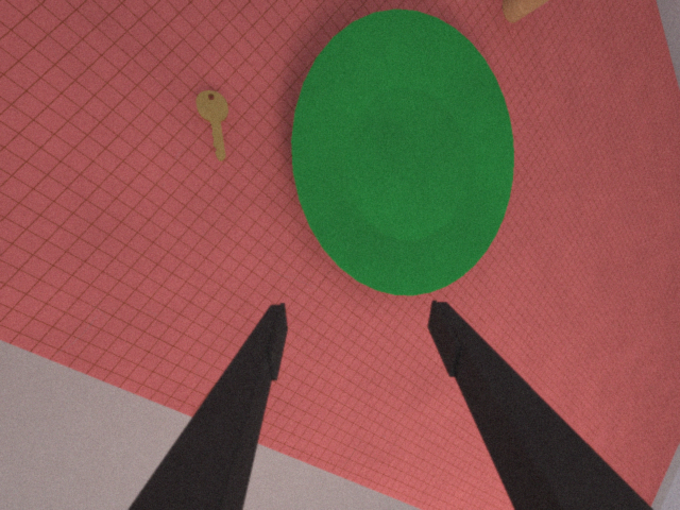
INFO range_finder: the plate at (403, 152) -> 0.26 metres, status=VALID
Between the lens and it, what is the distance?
0.26 metres from the camera.

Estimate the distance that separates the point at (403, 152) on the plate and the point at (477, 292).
0.19 metres

